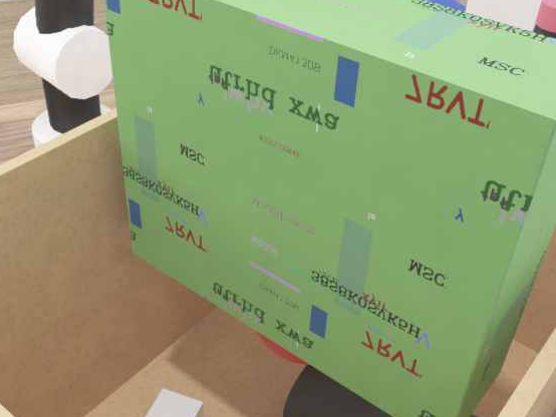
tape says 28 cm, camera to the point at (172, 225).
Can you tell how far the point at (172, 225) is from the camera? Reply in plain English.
It's 28 cm.
